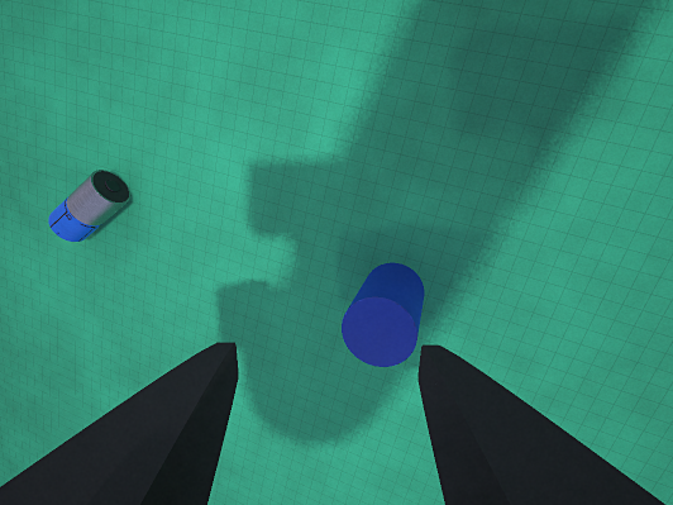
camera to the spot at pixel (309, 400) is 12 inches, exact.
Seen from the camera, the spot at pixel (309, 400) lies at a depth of 12 inches.
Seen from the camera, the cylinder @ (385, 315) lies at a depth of 8 inches.
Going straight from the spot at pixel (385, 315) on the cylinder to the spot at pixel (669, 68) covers 7 inches.
